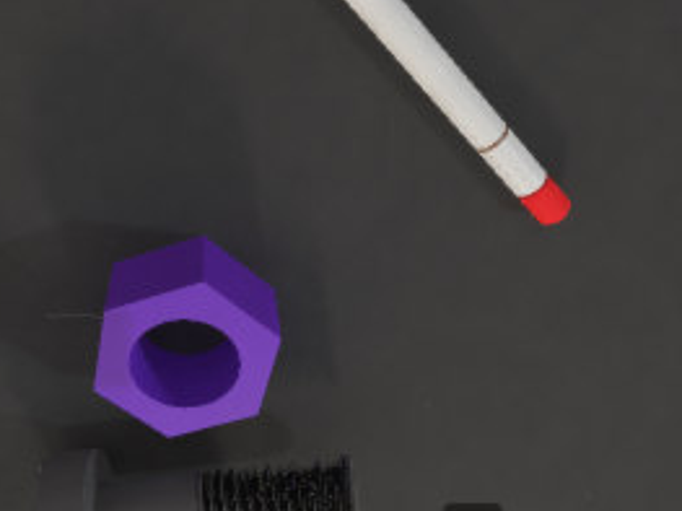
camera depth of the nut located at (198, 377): 18 centimeters.
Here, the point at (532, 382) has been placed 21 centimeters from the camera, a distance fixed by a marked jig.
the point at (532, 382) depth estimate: 21 centimeters.
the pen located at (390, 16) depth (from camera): 15 centimeters.
